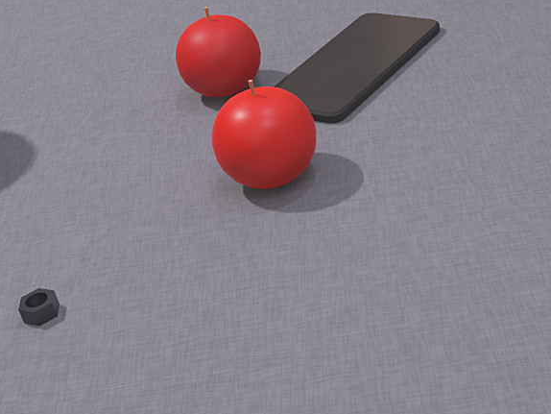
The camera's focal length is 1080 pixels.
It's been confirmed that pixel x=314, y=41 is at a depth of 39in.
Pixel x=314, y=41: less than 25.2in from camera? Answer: No.
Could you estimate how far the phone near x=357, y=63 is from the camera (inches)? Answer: 36
